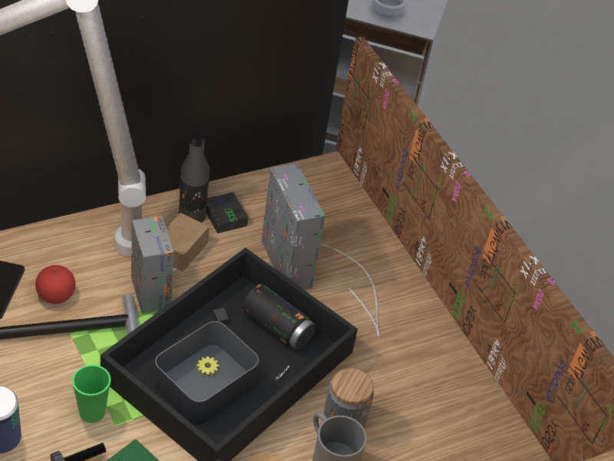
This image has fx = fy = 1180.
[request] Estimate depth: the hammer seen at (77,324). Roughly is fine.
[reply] approx. 230 cm
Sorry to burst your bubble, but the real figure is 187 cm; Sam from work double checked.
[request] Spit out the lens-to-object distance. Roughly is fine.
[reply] 187 cm
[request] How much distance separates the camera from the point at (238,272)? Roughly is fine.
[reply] approx. 198 cm
